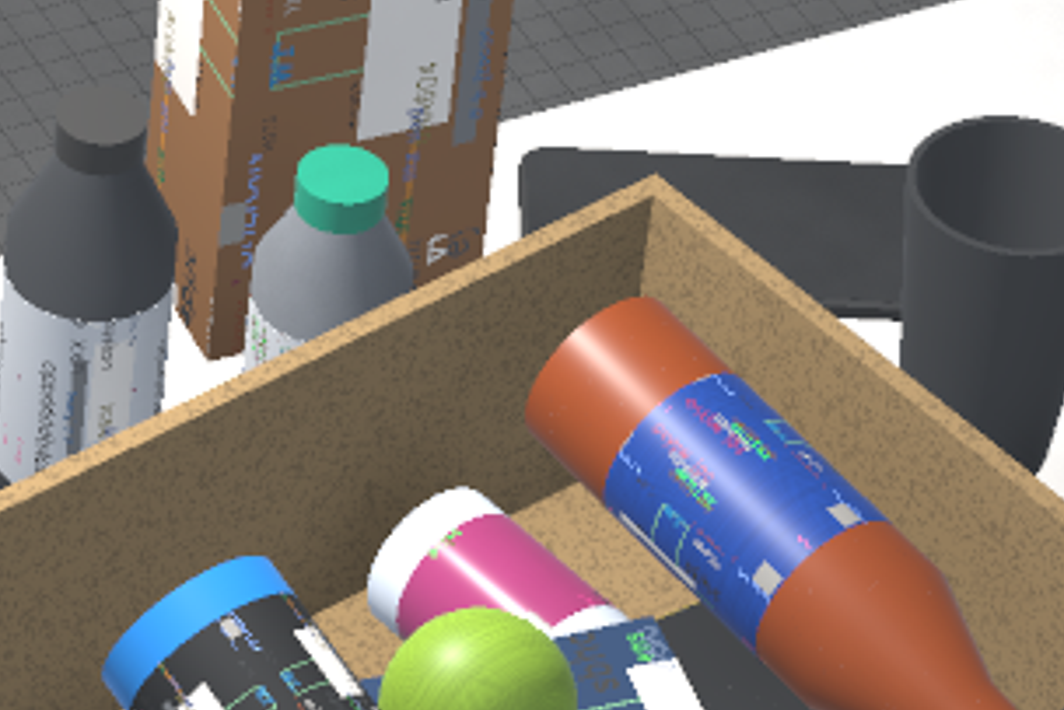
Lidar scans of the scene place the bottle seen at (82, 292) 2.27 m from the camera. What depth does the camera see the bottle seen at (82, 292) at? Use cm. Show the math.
Depth = 227.0 cm, as given
No estimate is needed, so the answer is 227.0 cm.
